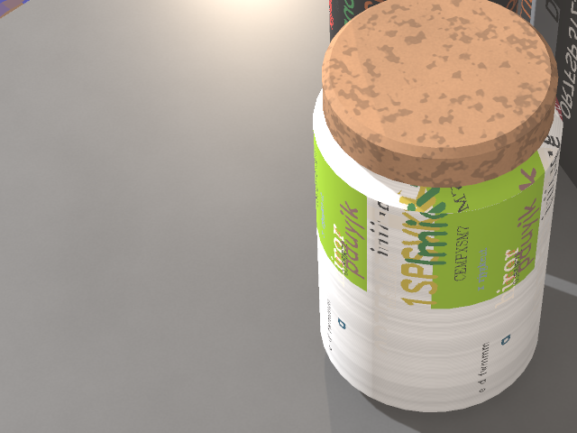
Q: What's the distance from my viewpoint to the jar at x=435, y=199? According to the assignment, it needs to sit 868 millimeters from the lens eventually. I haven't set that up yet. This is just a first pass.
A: 462 millimeters.
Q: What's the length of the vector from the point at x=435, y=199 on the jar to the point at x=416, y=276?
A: 30 millimeters.
